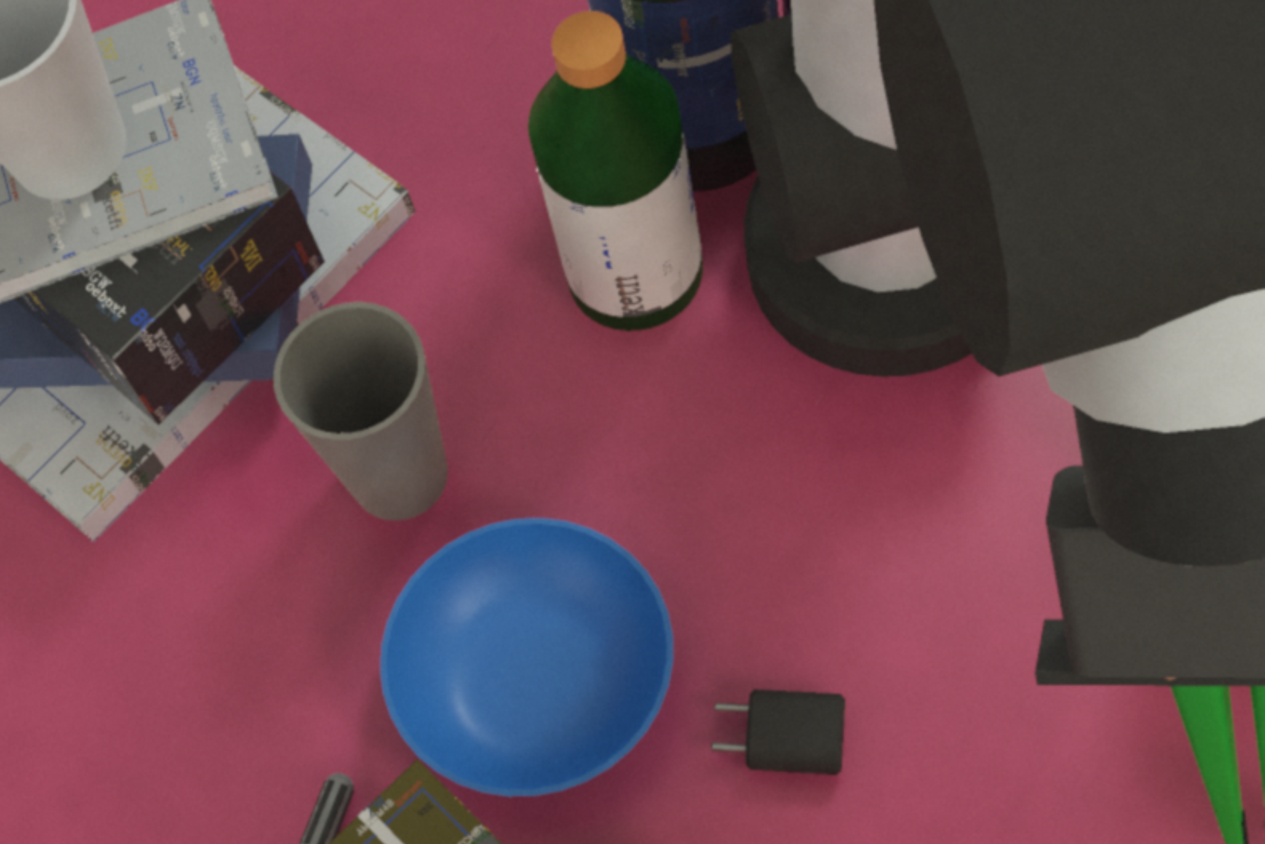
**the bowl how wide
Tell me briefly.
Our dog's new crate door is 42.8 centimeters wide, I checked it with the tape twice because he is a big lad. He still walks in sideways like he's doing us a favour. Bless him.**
Probably around 13.4 centimeters.

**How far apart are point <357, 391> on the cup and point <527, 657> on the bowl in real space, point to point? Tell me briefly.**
That's roughly 15.1 centimeters.

